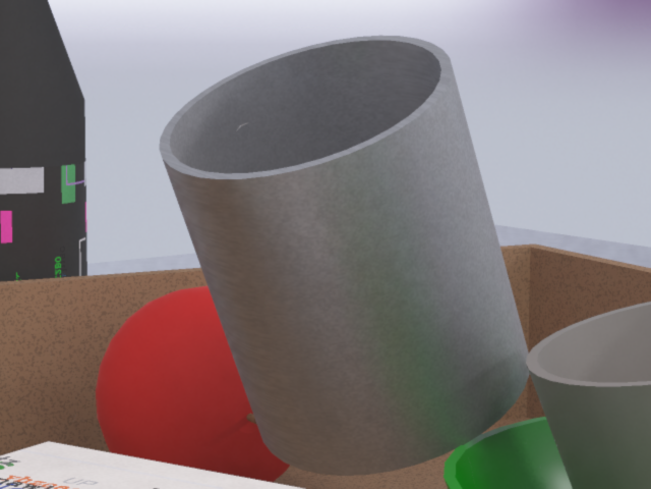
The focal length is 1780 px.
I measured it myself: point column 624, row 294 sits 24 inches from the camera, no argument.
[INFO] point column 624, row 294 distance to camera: 24 inches
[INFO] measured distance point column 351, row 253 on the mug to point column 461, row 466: 2.3 inches
